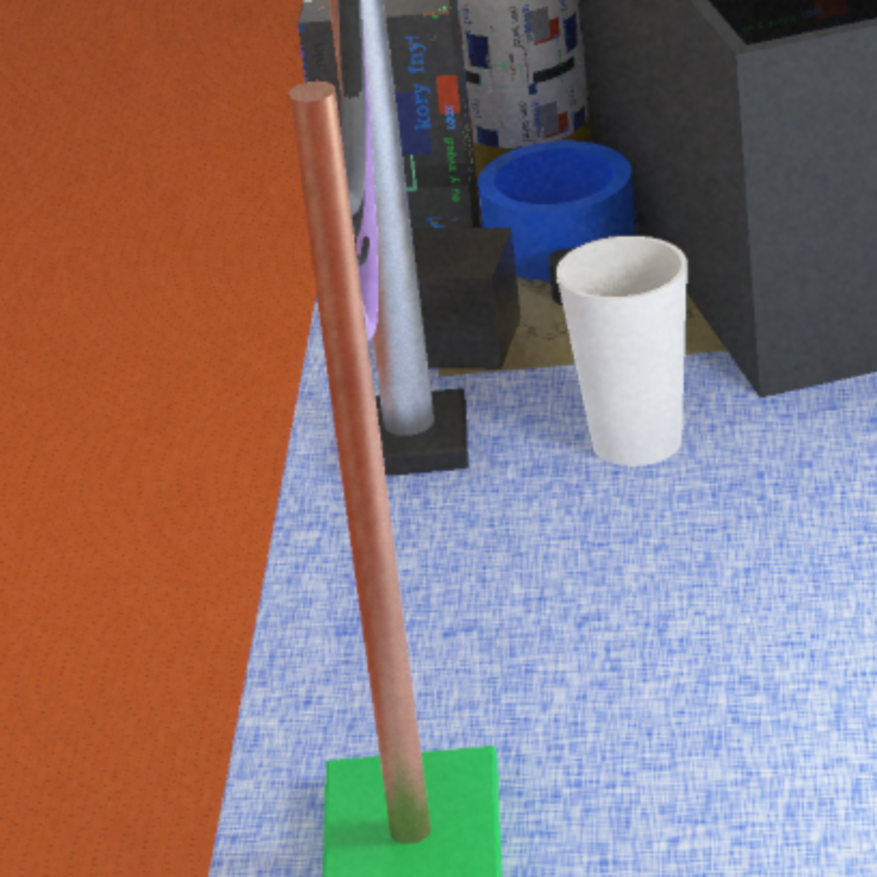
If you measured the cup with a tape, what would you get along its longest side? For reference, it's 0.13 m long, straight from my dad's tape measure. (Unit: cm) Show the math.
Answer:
True span = 13.0 cm (your figure)
Answer: 13.0 cm
